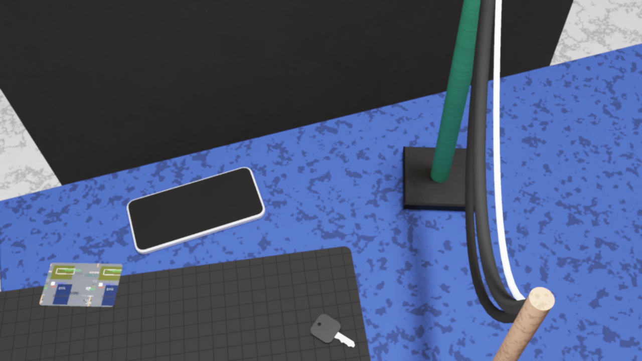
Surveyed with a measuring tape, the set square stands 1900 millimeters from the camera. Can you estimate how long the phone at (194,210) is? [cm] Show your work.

Depth ≈ 82.3 cm
Endpoints: (131, 229), (258, 191)
Size in the image = √((258 - 131)² + (229 - 191)²) = 133 px
Focal length ≈ 670 px
Physical size = depth × size in the image / focal length = 82.3 × 133 / 670 = 16.3 cm
